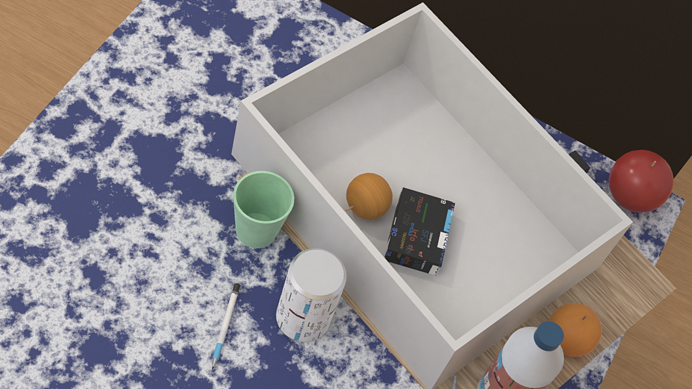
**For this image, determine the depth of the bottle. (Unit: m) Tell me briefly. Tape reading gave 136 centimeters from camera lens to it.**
1.36 metres, as you mentioned.

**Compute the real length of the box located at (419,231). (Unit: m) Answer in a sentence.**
It's 0.1 metres long.

